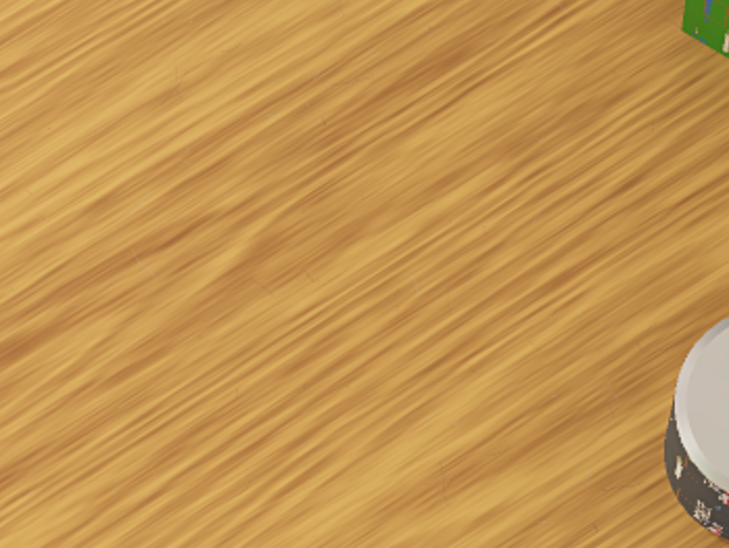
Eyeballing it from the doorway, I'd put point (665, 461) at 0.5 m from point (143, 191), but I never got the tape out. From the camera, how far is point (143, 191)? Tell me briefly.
I'd estimate 1.271 m.

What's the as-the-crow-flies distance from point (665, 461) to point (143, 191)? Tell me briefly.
About 0.239 m.

